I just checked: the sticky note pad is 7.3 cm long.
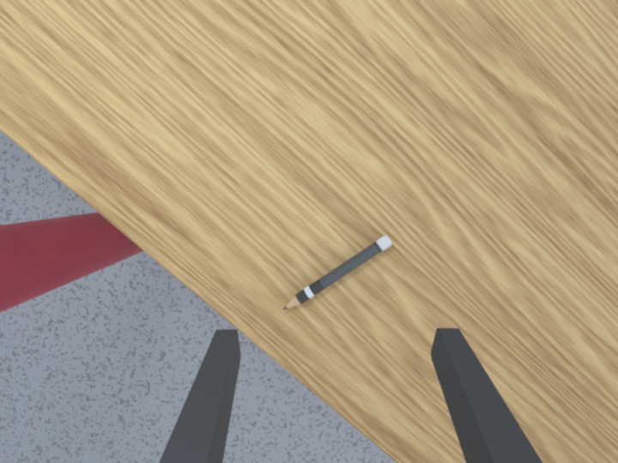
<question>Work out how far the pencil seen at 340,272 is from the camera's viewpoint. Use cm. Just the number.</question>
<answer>28.4</answer>
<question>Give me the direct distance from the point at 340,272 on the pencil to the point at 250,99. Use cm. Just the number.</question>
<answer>14.5</answer>
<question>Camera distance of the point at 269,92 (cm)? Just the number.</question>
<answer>27.5</answer>
